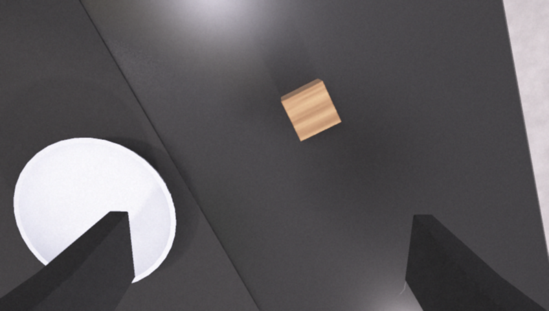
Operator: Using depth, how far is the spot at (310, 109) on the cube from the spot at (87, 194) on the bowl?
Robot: 16 cm.
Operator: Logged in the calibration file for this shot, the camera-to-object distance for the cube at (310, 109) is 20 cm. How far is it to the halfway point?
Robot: 10 cm.
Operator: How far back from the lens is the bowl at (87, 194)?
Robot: 23.5 cm.
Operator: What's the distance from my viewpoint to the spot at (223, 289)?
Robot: 25.6 cm.
